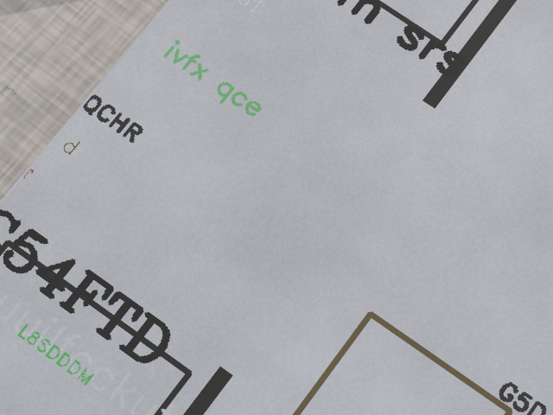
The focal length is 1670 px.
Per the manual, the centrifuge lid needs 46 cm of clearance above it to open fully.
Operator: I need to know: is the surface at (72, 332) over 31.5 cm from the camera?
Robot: Yes.
